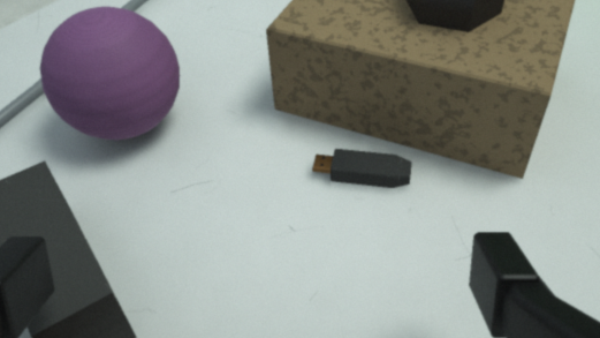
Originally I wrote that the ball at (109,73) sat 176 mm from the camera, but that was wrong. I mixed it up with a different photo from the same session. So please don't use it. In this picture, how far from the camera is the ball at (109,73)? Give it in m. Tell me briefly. Close to 0.197 m.
